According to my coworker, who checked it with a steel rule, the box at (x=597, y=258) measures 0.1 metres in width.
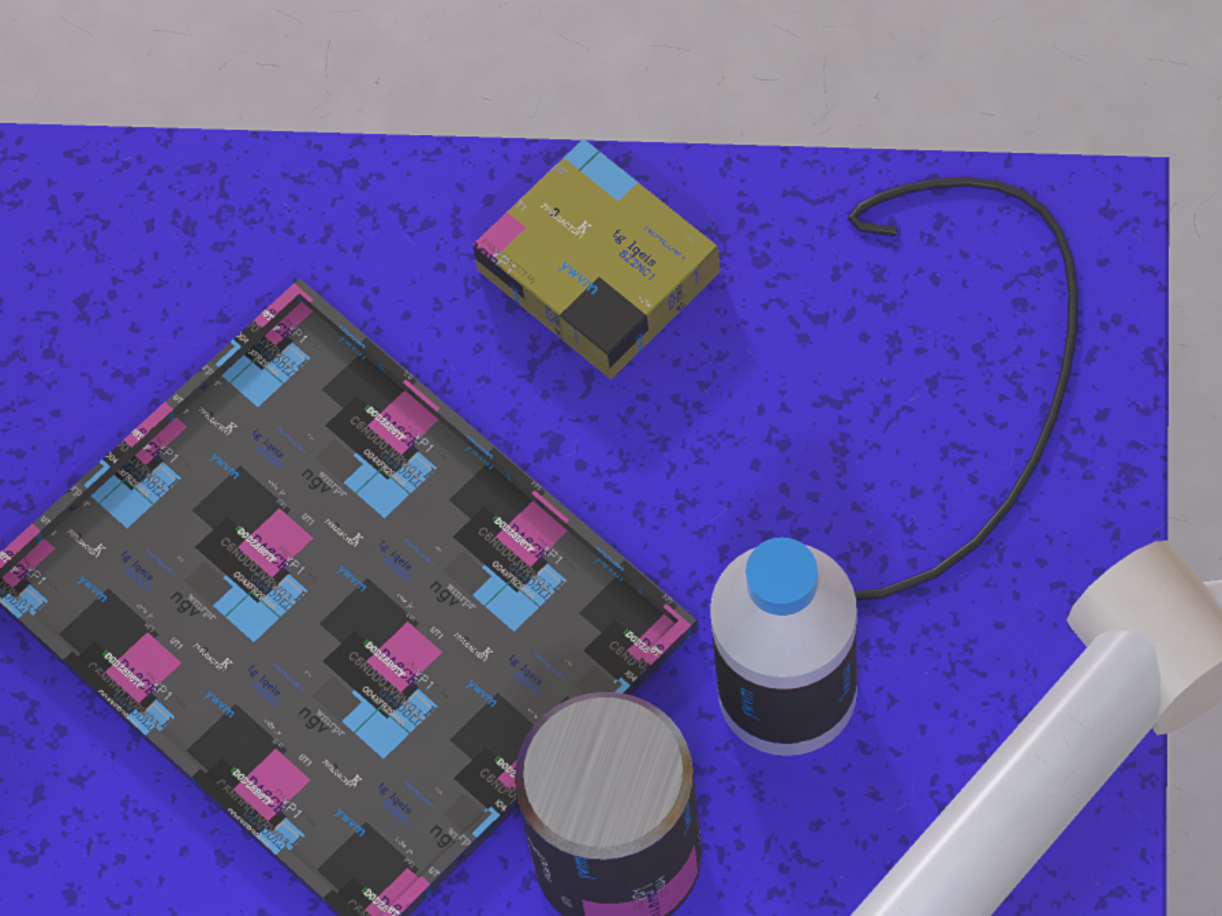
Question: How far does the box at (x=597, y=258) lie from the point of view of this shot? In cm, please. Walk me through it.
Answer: Physical span = 10.0 cm (as stated)
Edge pixels: (523, 197), (671, 319)
Span in the image = √((671 − 523)² + (319 − 197)²) = 192 px
Focal length ≈ 3950 px
Distance = focal length × physical span ÷ span in the image = 3950 × 10.0 ÷ 192 = 205.7 cm
